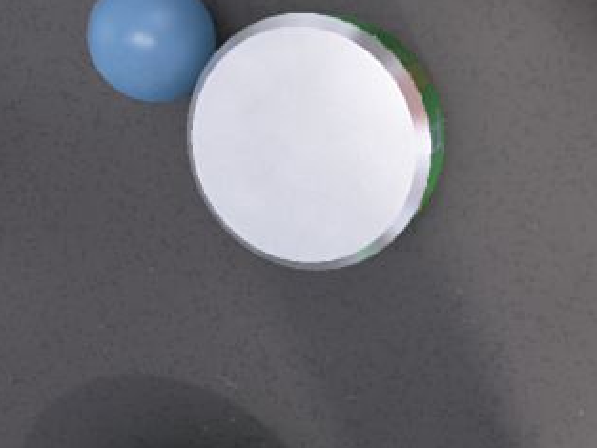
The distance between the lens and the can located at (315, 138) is 0.238 m.
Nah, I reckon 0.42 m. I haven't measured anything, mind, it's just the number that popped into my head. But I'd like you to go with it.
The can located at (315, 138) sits 0.238 m from the camera.
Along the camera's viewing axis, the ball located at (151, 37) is 0.244 m out.
